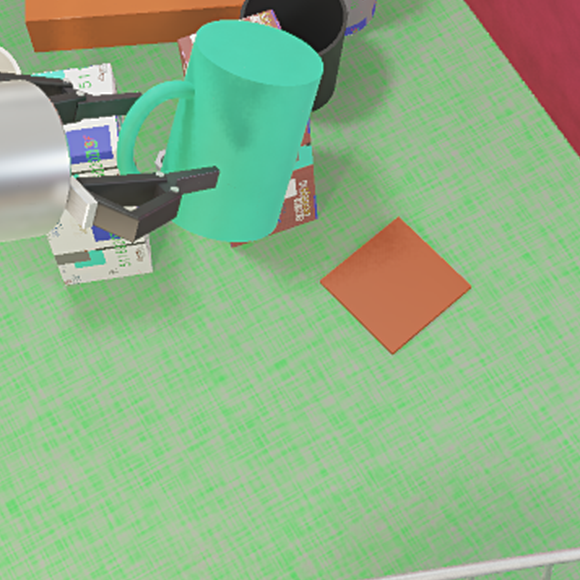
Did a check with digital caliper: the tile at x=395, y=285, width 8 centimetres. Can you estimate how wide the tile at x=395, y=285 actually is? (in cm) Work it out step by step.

Actual size = 8.0 cm (given)
So the width is 8.0 cm.
